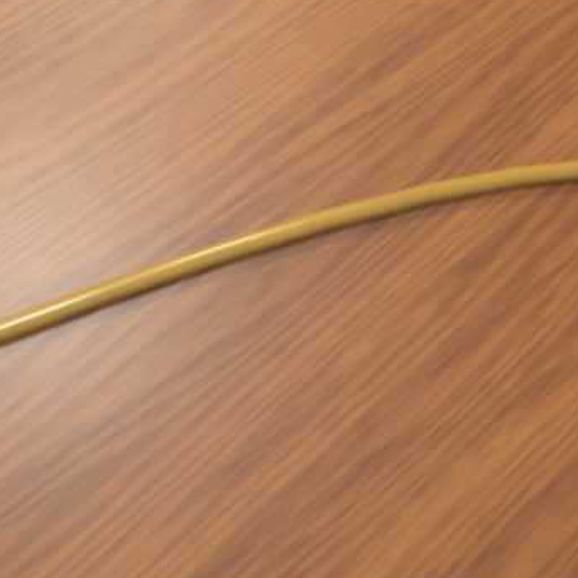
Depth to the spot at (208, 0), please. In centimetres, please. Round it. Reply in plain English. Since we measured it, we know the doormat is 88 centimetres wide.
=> Around 22 centimetres.
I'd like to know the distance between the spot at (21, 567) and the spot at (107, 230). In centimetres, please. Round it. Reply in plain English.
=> ~8 centimetres
